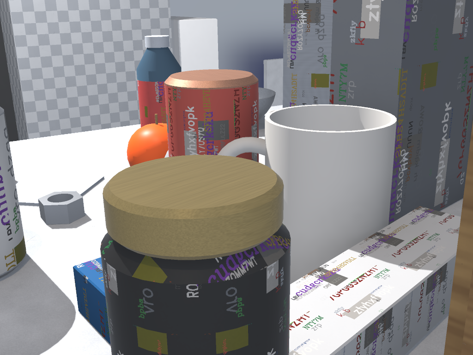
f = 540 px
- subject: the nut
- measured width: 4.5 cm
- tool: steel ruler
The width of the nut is 4.5 cm.
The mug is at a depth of 40.4 cm.
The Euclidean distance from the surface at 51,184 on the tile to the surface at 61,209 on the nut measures 13.2 cm.
